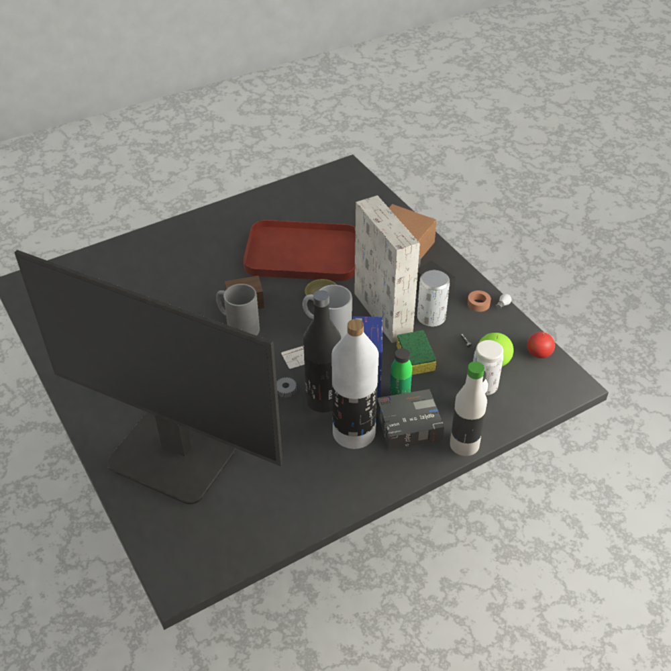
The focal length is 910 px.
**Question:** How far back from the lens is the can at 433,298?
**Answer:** 2.04 m.

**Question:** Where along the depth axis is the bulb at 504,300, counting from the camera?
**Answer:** 2.13 m.

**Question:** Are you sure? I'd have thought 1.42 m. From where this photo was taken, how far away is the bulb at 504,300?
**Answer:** 2.13 m.

